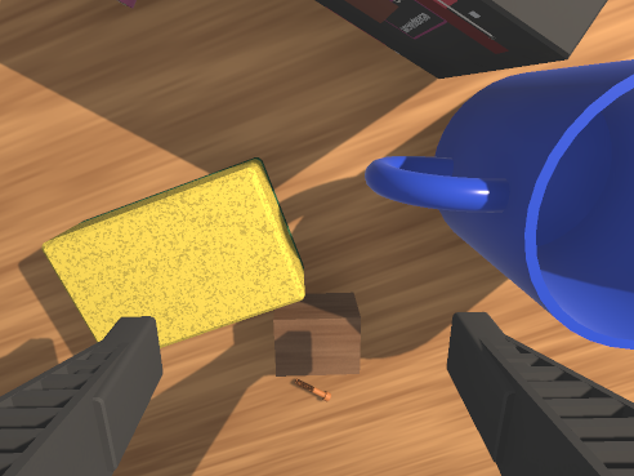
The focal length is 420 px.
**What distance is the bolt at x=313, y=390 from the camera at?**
Depth: 8.5 in.

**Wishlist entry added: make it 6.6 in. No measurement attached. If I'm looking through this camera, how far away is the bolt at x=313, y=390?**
Close to 8.5 in.

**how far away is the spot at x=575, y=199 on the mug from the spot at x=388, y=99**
Straight line: 3.8 in.

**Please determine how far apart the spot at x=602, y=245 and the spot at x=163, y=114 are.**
Looks like 7.4 in.

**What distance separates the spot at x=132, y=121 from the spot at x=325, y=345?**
approx 4.9 in

